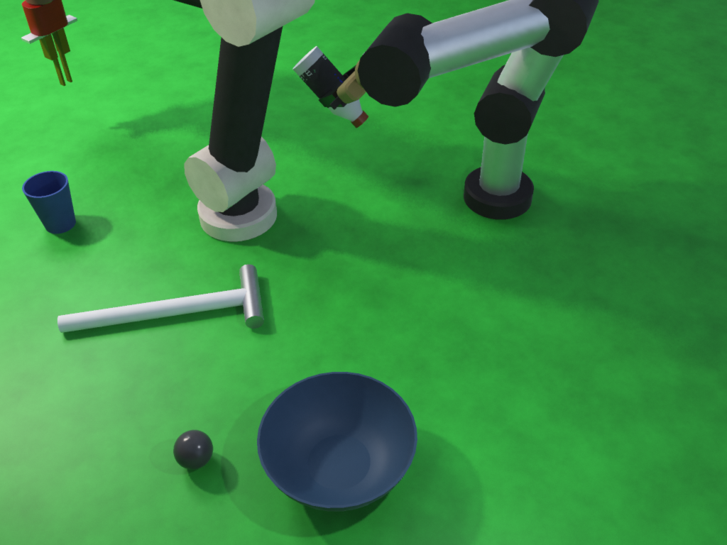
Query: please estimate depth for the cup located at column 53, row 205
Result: It's about 47.9 inches away.
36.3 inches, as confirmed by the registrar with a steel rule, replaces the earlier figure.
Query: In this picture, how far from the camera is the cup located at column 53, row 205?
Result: 36.3 inches.
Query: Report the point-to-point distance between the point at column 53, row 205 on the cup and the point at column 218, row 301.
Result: 10.1 inches
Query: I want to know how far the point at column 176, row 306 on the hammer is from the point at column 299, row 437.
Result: It comes to 8.7 inches.
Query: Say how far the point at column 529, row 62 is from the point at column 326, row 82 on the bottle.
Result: 10.3 inches
